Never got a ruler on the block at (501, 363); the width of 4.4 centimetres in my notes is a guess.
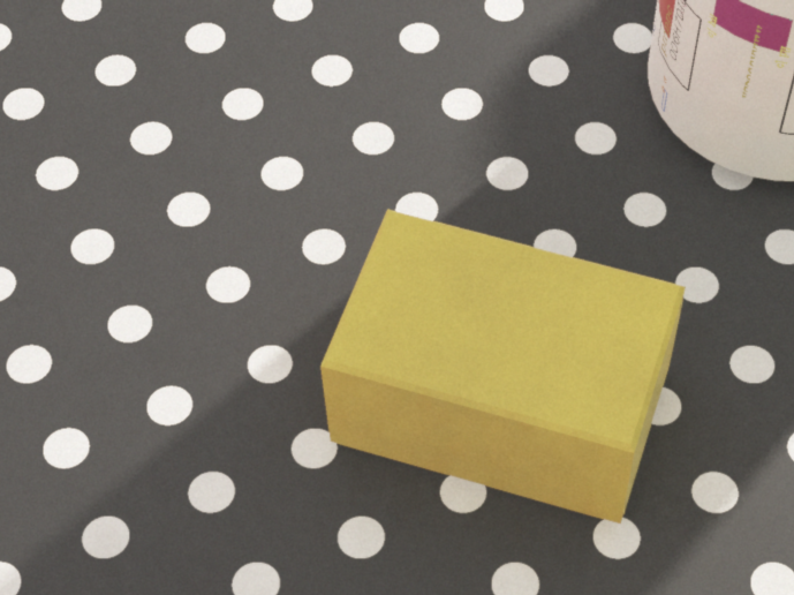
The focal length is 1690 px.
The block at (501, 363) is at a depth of 34.5 centimetres.
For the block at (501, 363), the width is 6.7 centimetres.
